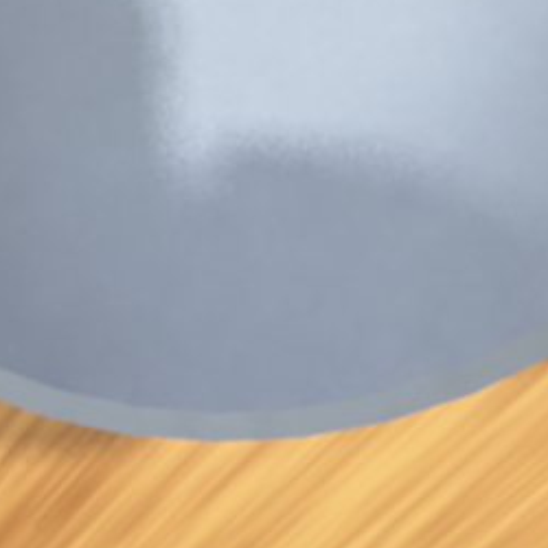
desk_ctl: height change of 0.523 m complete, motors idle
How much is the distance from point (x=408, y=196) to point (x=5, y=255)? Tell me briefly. Estimated: 0.033 m.
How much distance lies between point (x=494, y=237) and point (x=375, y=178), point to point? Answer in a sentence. I'd say 0.011 m.
